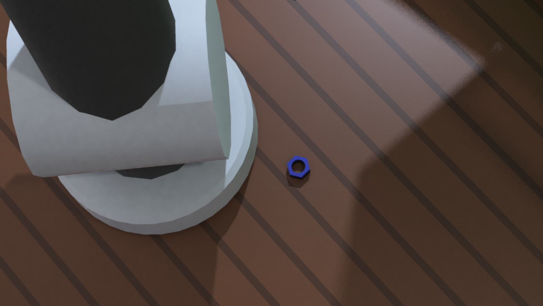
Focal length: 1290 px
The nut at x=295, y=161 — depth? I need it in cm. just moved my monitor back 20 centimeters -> 81
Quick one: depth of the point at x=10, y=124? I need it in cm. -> 84
